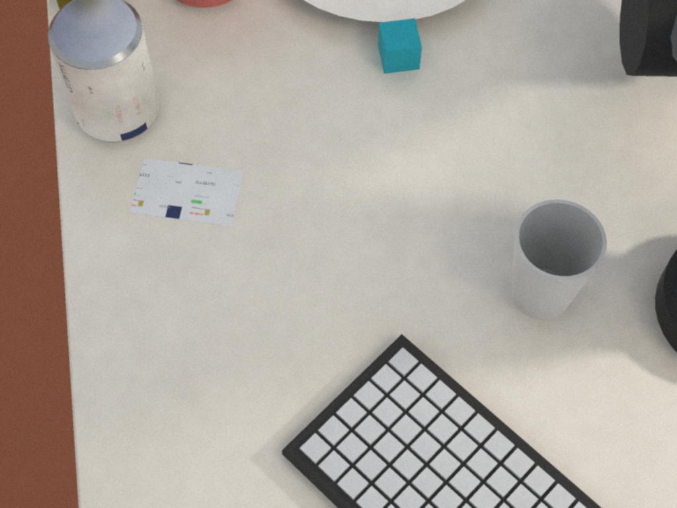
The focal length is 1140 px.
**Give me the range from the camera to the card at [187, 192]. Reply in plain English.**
96 cm or so.

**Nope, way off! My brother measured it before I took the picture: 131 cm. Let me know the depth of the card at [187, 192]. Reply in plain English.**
It's 131 cm away.

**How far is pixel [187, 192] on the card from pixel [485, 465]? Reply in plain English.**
I get 46 cm.

